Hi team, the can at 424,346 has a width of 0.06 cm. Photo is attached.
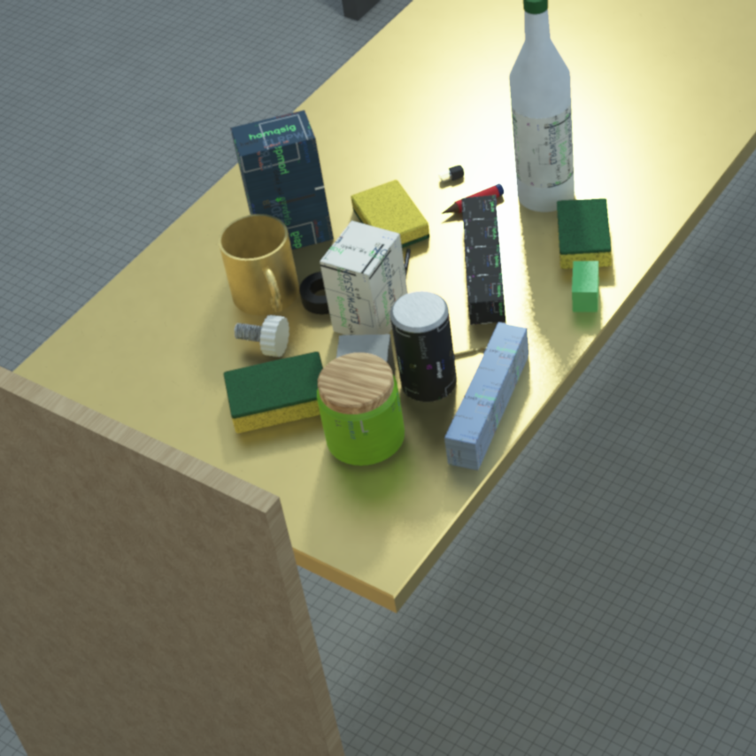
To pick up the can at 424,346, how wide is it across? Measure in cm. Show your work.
0.06 cm can't be right, so I'll go by the picture.
Distance ≈ 182.1 cm
Endpoints: (396, 350), (453, 342)
Apparent size = √((453 − 396)² + (350 − 342)²) = 58 px
Focal length ≈ 1630 px
Real size = distance × apparent size / focal length = 182.1 × 58 / 1630 = 6.5 cm
